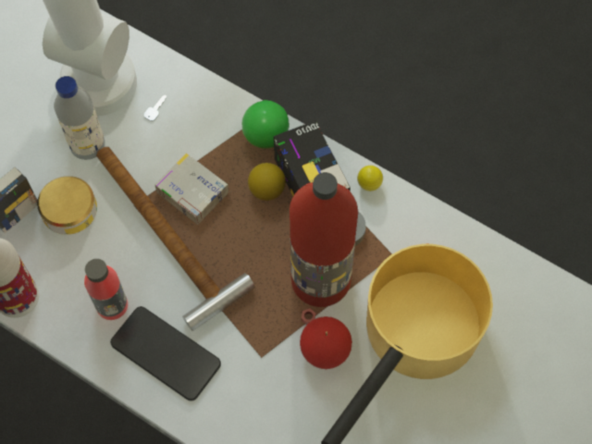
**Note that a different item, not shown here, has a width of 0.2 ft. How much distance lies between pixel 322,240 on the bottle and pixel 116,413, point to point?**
3.8 ft

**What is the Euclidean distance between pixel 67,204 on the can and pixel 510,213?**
4.2 ft

